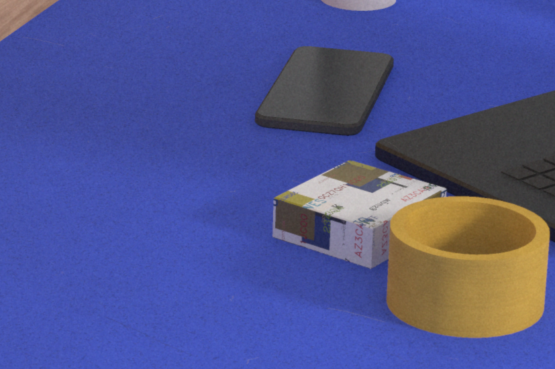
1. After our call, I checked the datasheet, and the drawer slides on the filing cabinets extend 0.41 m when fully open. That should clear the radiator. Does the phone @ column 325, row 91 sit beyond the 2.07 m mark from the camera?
No.
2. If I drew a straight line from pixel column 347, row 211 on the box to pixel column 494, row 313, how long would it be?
About 0.14 m, straight-line.
